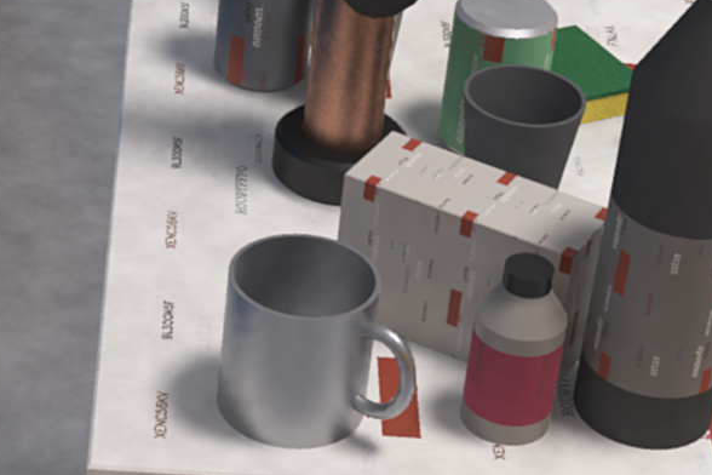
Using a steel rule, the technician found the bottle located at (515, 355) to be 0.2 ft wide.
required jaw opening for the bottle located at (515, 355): 0.2 ft
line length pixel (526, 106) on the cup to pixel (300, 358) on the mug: 1.3 ft
